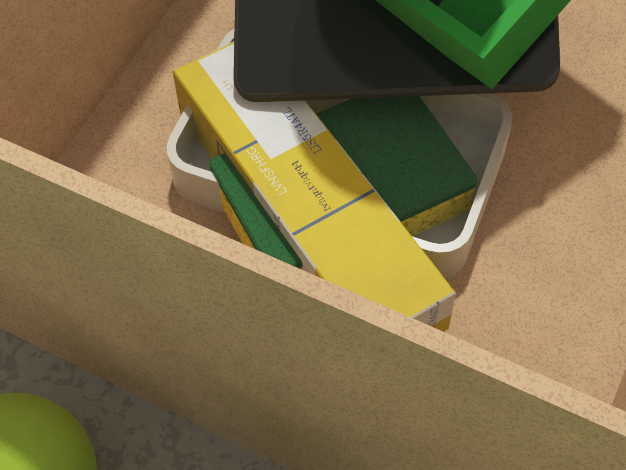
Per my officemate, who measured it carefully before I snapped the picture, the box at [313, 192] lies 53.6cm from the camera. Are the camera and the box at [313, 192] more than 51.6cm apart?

Yep.

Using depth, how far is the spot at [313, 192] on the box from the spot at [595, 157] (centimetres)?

16.1cm.

